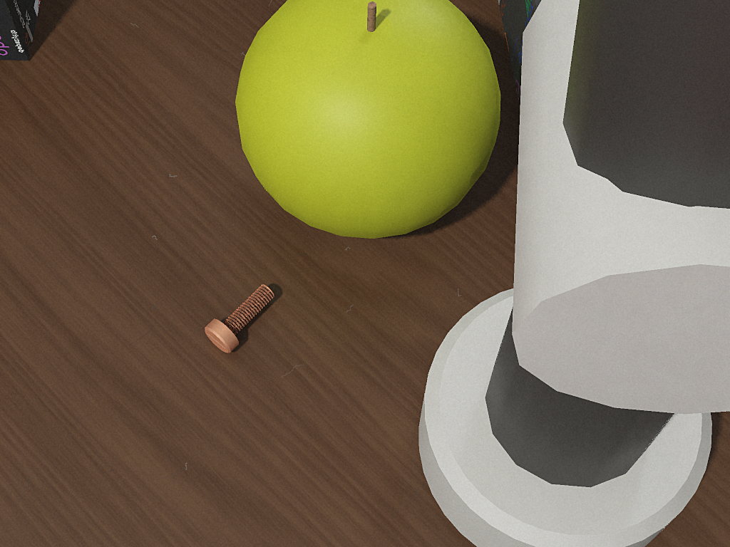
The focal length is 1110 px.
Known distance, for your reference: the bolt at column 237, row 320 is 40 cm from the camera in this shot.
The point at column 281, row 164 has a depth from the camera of 37.2 cm.
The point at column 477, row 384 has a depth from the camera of 35.8 cm.
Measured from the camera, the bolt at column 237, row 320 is 40 cm away.
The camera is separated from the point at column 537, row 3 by 41.7 cm.
